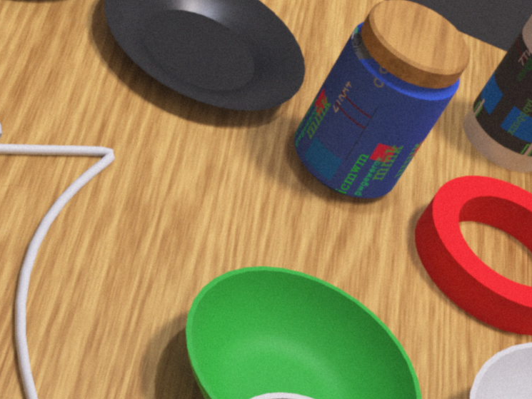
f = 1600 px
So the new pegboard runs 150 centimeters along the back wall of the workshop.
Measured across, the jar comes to 6.9 centimeters.
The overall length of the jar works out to 12.4 centimeters.
